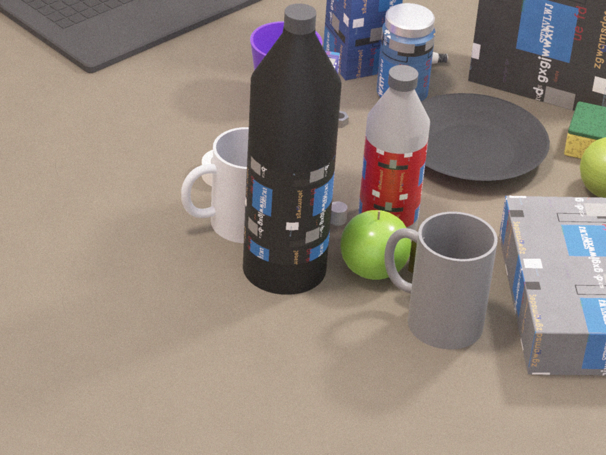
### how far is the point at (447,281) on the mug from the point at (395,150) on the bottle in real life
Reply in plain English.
My estimate is 0.18 m.

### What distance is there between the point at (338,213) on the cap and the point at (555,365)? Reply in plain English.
Around 0.31 m.

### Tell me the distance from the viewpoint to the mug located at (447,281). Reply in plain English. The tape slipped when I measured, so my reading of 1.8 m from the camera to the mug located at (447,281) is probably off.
I'd say 1.67 m.

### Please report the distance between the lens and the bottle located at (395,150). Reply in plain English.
Roughly 1.78 m.

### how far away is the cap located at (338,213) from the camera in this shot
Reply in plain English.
Close to 1.86 m.

